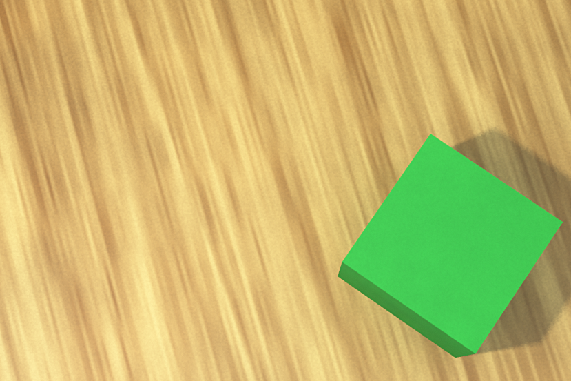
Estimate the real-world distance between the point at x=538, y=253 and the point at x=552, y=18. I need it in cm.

The distance from the point at x=538, y=253 to the point at x=552, y=18 is 10.2 cm.

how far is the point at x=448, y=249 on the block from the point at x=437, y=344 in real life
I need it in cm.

The point at x=448, y=249 on the block and the point at x=437, y=344 are 5.3 cm apart.

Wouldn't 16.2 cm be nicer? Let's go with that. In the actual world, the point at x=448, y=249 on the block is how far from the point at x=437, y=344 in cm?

The 3D distance between the point at x=448, y=249 on the block and the point at x=437, y=344 comes to 5.3 cm.

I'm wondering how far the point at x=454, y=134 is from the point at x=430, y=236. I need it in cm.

Measured in 3D, the distance from the point at x=430, y=236 to the point at x=454, y=134 is 6.5 cm.

